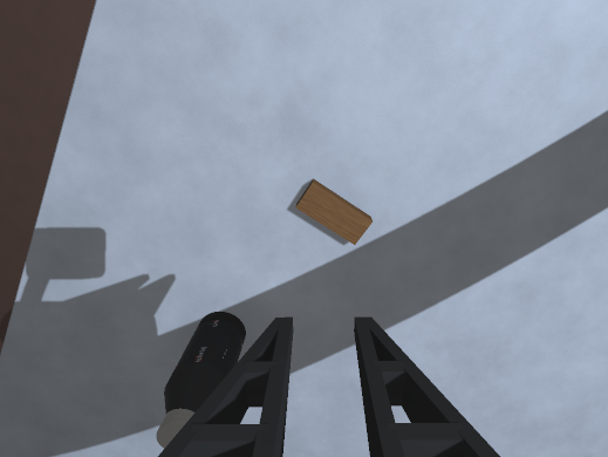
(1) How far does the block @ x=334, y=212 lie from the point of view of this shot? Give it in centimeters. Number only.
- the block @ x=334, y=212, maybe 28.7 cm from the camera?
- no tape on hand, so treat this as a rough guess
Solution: 31.3
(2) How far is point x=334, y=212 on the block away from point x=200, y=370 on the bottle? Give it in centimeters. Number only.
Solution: 17.2
